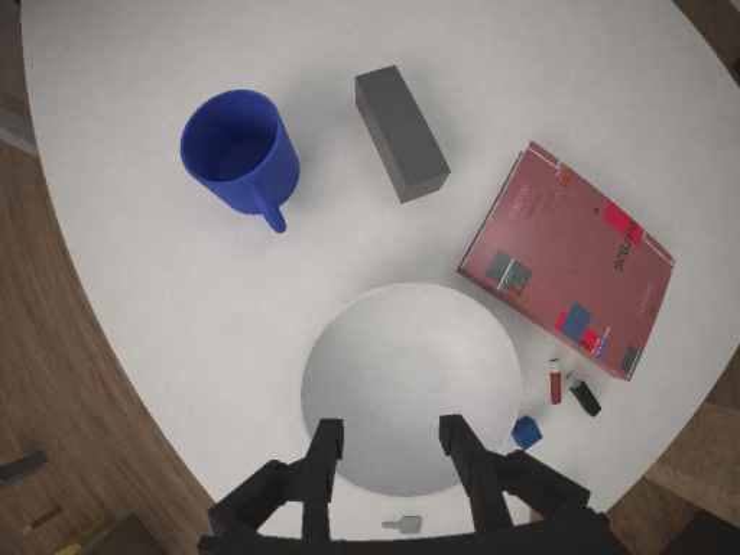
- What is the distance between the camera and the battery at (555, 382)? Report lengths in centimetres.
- Along the camera's viewing axis, the battery at (555, 382) is 31.2 centimeters out.
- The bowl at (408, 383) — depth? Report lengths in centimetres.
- The bowl at (408, 383) is at a depth of 31.6 centimeters.
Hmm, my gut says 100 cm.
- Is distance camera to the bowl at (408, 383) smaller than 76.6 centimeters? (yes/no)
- yes
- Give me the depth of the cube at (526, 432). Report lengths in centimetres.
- The cube at (526, 432) sits 29.6 centimeters from the camera.
